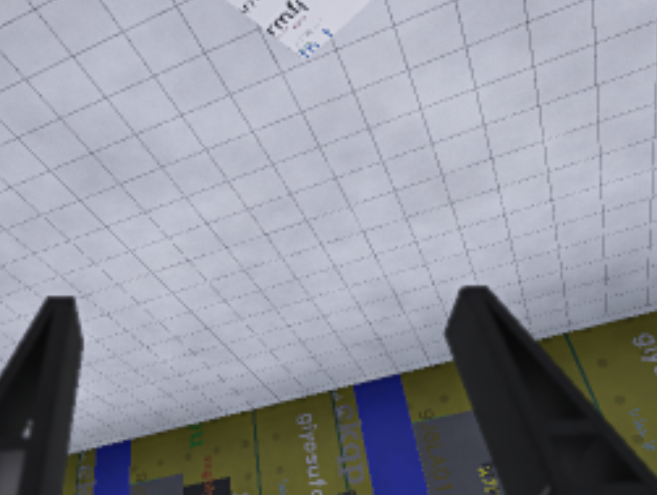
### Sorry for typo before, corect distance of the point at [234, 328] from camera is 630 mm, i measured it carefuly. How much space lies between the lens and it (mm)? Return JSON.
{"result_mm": 630}

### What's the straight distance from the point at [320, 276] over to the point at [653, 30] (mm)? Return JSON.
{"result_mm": 295}

